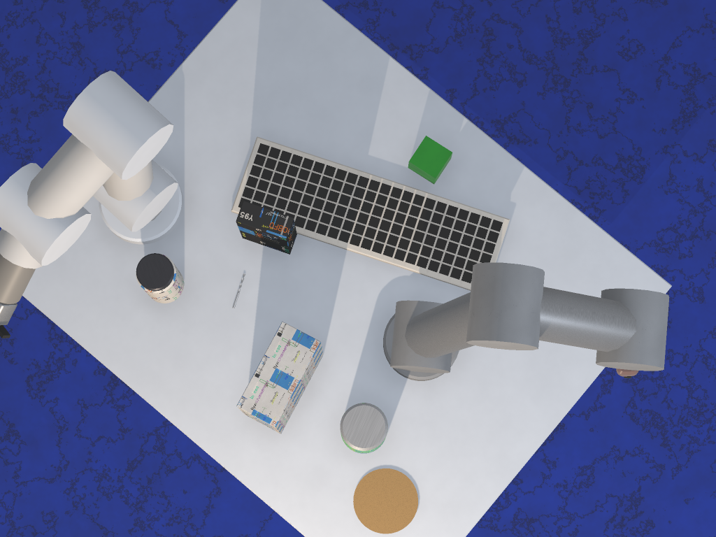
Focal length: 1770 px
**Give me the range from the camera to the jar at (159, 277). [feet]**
8.9 ft

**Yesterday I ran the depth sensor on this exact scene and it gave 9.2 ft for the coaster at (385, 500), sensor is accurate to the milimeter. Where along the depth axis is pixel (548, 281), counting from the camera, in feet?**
9.4 ft

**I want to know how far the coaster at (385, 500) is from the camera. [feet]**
9.2 ft

